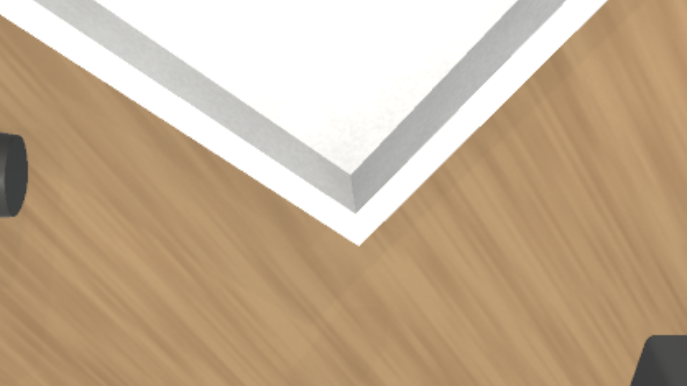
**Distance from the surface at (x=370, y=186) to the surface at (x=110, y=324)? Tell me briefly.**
Looks like 6.3 centimetres.

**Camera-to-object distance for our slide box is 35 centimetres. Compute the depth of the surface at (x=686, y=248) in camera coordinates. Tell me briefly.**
Around 16.2 centimetres.

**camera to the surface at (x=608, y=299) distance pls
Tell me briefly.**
16.8 centimetres.

